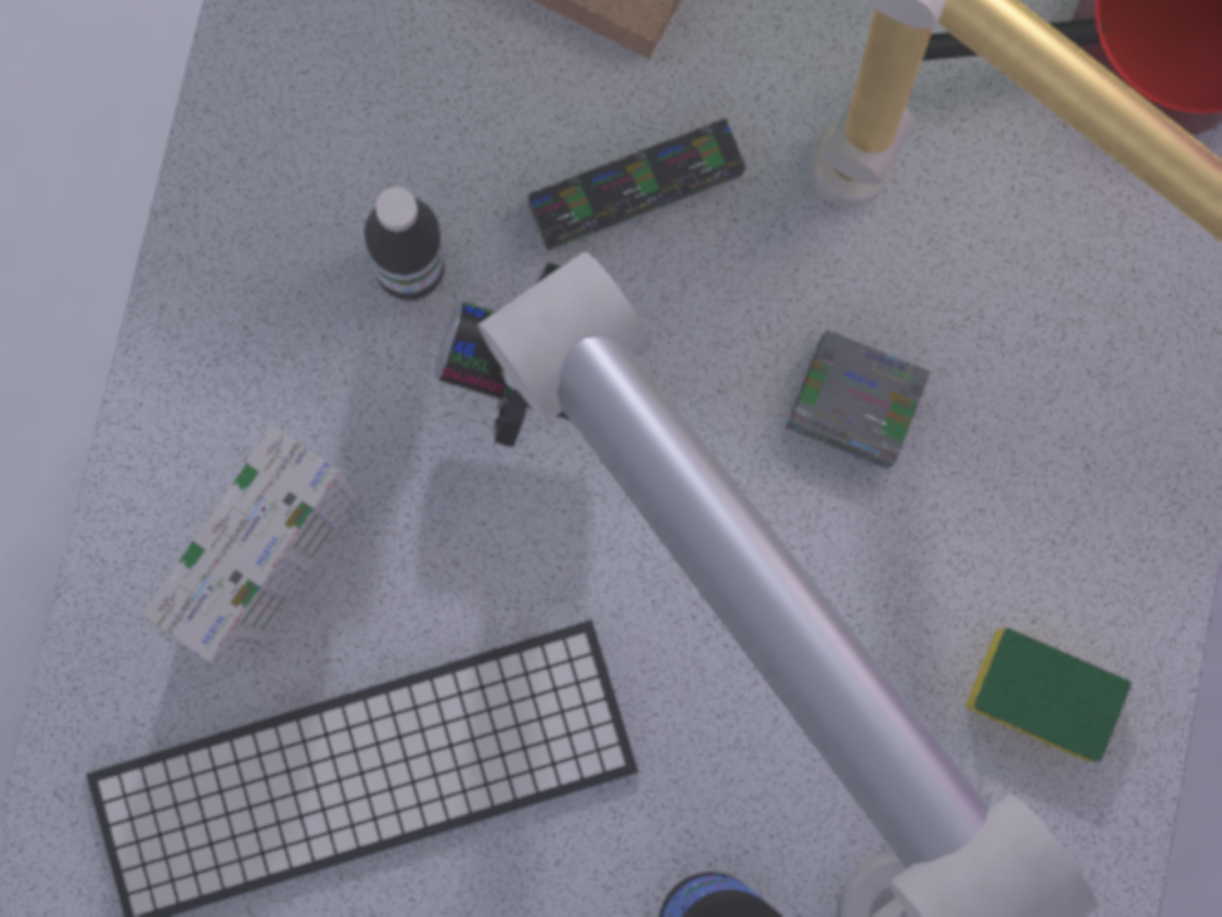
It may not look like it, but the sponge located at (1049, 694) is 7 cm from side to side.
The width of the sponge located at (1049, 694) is 7 cm.
